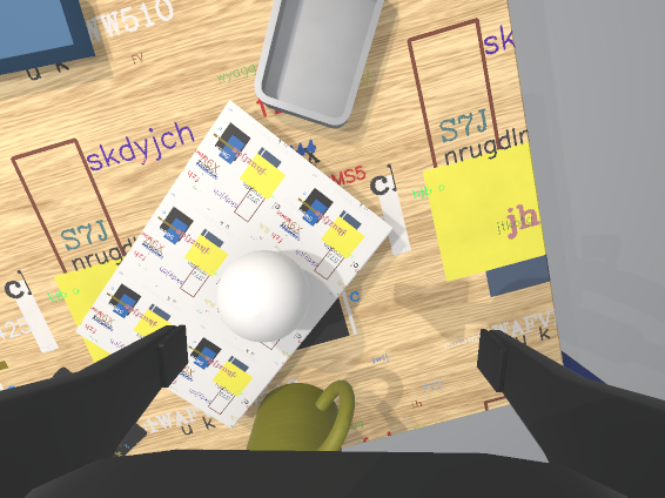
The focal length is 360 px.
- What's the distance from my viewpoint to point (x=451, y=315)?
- 27.9 centimeters
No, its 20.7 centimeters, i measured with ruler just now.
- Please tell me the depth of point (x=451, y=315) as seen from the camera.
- 20.7 centimeters
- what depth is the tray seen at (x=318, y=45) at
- 17.6 centimeters
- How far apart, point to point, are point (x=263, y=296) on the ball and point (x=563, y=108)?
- 92.5 centimeters
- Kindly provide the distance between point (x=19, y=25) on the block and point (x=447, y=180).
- 21 centimeters
